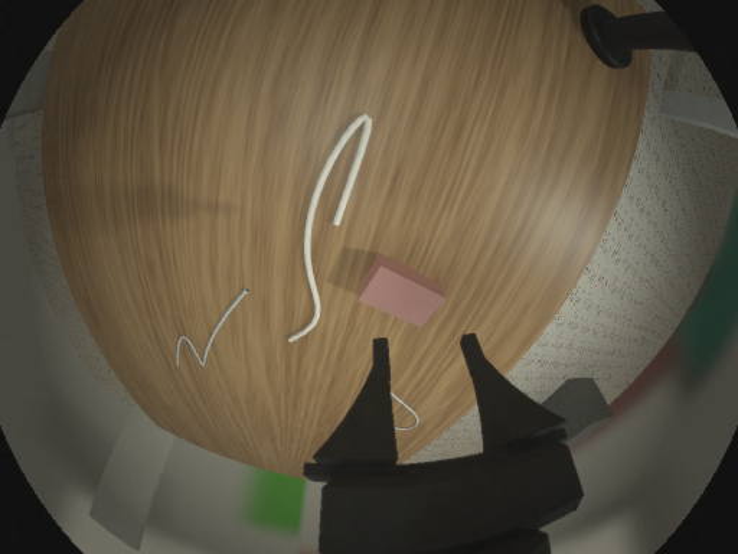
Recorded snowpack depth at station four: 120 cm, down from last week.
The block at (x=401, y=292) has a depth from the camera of 25.5 cm.
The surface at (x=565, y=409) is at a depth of 148.3 cm.
